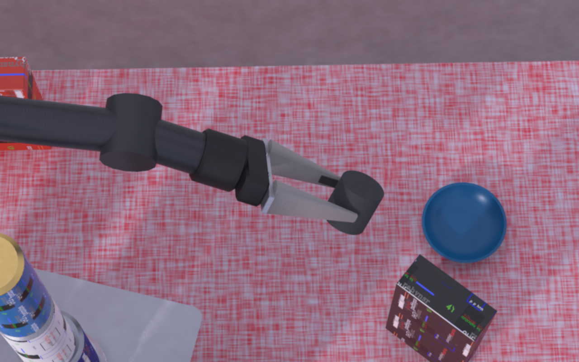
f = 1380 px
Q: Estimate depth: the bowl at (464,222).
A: 152 cm
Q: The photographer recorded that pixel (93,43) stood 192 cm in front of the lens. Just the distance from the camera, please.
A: 192 cm
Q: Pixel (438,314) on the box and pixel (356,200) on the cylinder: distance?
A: 16 cm
